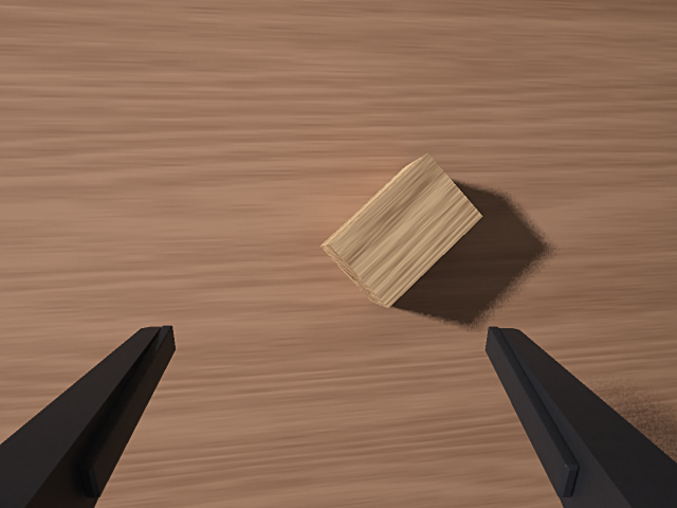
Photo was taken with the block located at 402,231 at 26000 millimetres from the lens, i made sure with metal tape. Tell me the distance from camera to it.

I think there's been a mix-up: it looks like 200 millimetres, not 26000 millimetres.

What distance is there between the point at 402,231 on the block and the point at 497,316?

75 millimetres

